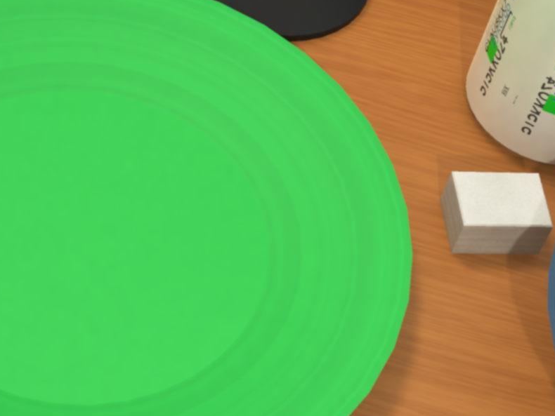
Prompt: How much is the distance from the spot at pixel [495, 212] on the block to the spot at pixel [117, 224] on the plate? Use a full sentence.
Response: The Euclidean distance from the spot at pixel [495, 212] on the block to the spot at pixel [117, 224] on the plate measures 15.2 cm.

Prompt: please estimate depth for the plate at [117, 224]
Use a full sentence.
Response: The plate at [117, 224] has a depth from the camera of 58.9 cm.

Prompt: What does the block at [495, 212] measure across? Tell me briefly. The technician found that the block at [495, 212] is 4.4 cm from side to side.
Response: The true width of the block at [495, 212] is 4.4 cm.

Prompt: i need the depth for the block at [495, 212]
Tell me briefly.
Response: The block at [495, 212] sits 61.6 cm from the camera.

